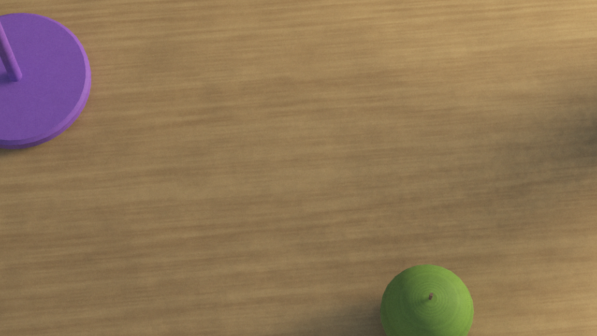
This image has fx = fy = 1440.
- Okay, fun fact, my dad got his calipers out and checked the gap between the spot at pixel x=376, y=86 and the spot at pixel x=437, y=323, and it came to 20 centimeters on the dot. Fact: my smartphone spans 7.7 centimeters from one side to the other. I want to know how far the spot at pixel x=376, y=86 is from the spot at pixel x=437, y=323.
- The answer is 20 centimeters.
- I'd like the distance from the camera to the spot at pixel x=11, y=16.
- 103.2 centimeters.
